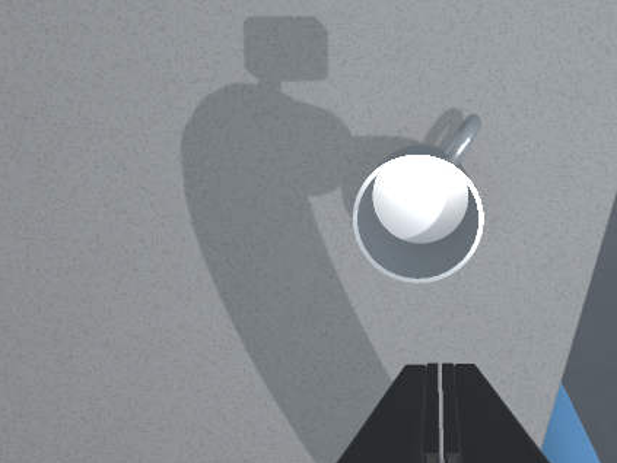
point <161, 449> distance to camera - 52.7 centimeters
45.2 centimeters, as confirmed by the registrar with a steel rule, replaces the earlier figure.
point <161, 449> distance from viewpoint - 45.2 centimeters
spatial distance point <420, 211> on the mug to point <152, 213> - 19.4 centimeters
